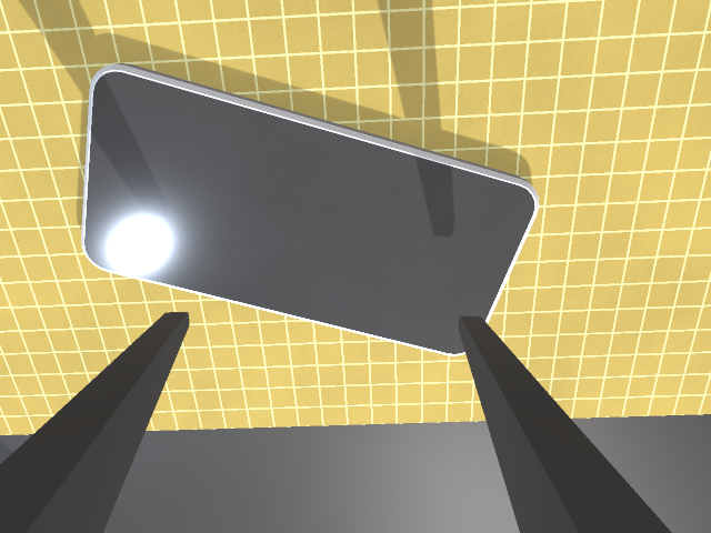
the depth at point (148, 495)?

9.6 inches

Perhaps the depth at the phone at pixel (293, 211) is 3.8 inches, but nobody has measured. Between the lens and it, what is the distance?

6.8 inches

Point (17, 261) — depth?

7.5 inches

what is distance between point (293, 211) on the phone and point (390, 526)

6.7 inches

